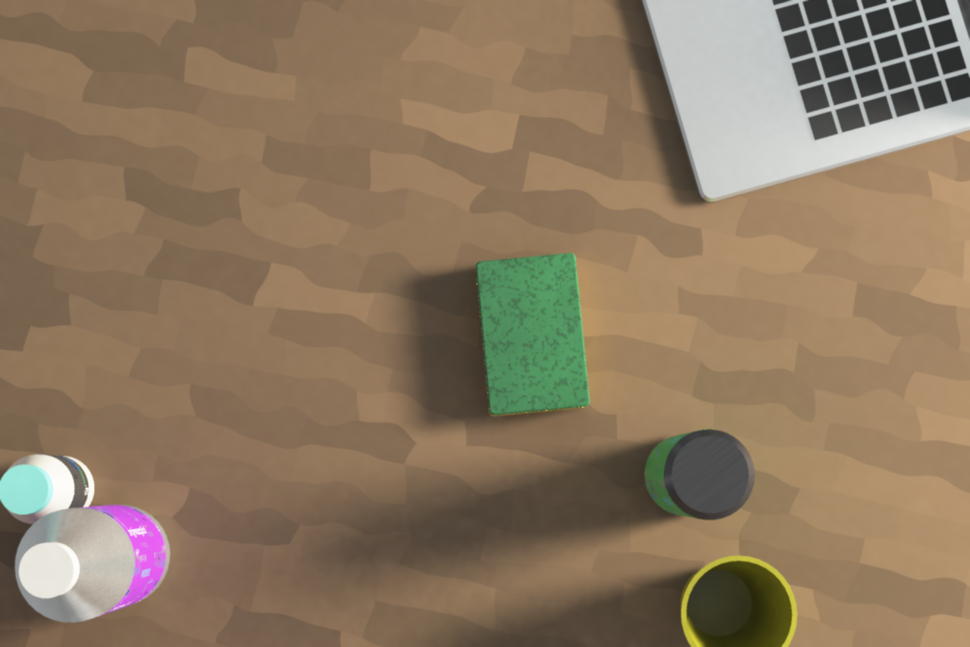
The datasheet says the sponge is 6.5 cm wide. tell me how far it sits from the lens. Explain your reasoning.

Actual span = 6.5 cm (from the question)
Edge pixels: (482, 339), (582, 329)
Span in pixels = √((582 - 482)² + (339 - 329)²) = 100 px
Focal length ≈ 1740 px
Distance from the camera = focal length × actual span / span in pixels = 1740 × 6.5 / 100 = 113.1 cm
